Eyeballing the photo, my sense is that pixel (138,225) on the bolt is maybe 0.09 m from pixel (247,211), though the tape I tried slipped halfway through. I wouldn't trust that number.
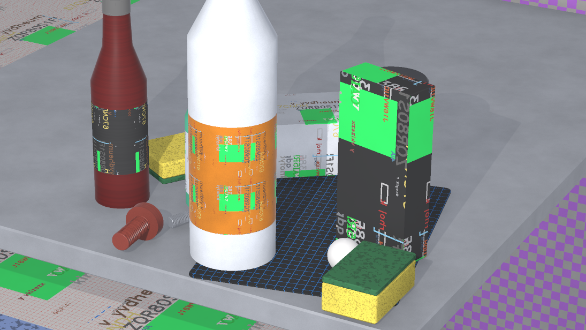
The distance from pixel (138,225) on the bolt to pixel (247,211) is 0.13 m.
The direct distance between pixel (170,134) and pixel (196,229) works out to 0.34 m.
